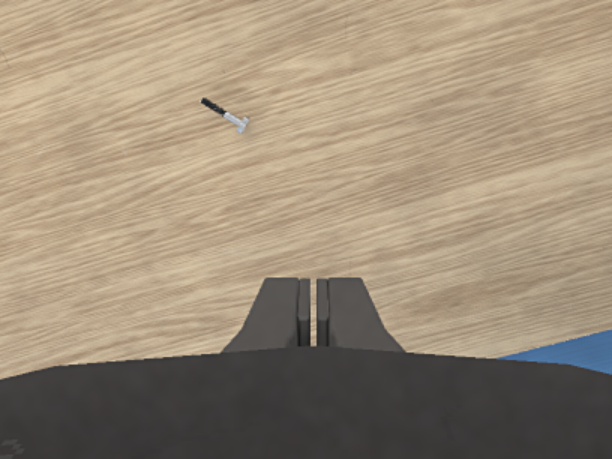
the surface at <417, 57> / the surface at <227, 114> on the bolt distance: 12.9 centimetres
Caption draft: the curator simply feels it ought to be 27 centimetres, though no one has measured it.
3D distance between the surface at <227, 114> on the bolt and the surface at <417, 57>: 12.9 centimetres
